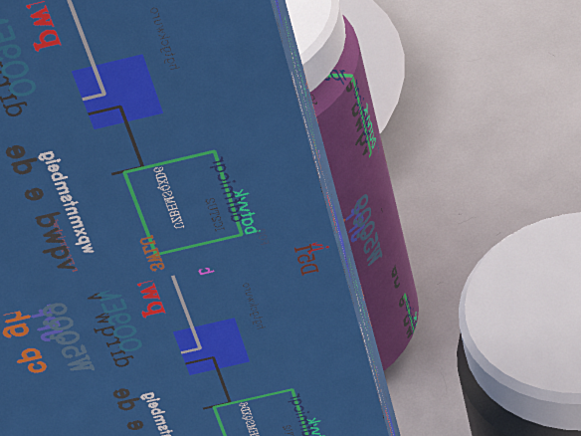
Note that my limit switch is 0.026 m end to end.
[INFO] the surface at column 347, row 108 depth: 0.529 m
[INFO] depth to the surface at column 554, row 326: 0.455 m
